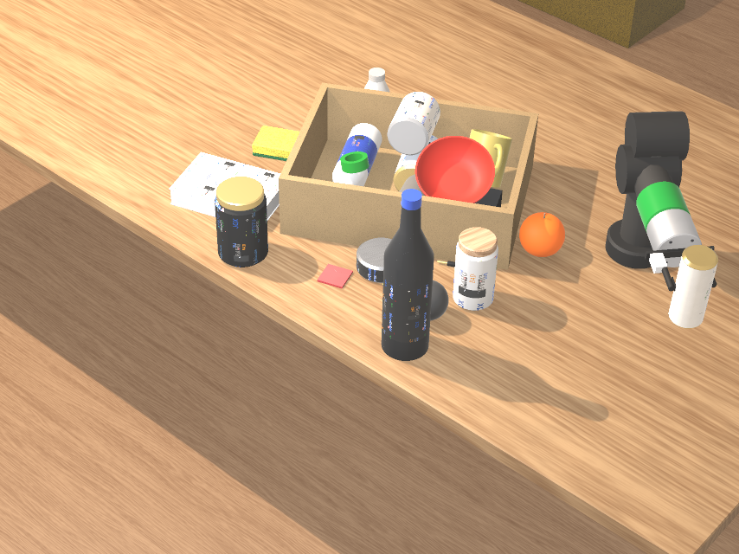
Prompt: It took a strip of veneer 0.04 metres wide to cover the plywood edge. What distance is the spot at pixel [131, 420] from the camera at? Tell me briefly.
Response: That's 3.16 metres.

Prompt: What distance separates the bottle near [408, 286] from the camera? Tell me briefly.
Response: 2.23 metres.

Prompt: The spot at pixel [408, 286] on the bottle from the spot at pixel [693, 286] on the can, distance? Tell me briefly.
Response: Roughly 0.42 metres.

